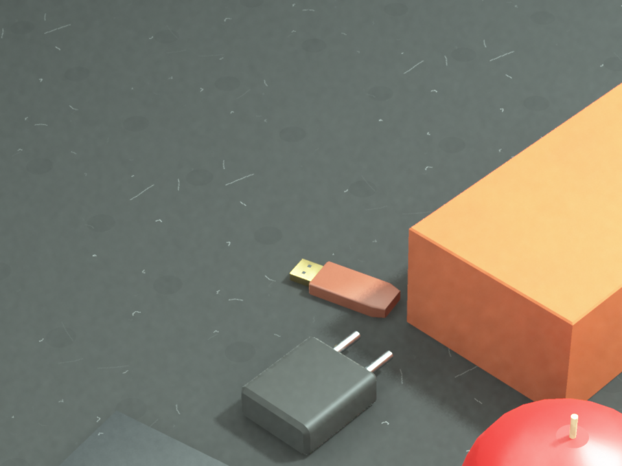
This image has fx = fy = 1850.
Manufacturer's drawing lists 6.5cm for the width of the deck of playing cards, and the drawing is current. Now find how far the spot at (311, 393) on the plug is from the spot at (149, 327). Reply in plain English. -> That's roughly 9.7cm.
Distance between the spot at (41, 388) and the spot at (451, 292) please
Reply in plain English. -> Looks like 18.3cm.
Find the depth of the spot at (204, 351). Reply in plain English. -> 82.4cm or so.
